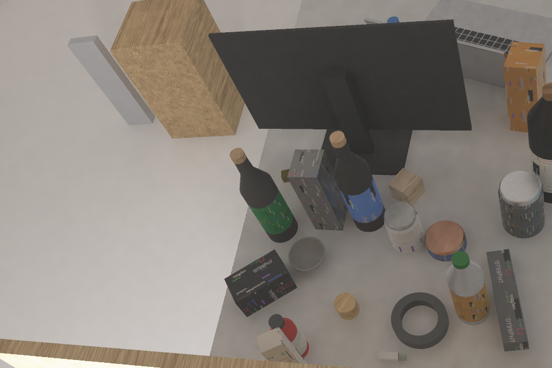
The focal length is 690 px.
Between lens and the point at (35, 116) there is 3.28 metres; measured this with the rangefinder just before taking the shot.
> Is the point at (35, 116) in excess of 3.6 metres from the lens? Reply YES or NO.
NO
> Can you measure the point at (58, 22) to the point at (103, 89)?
about 1.08 metres
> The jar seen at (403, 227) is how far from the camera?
about 1.25 metres
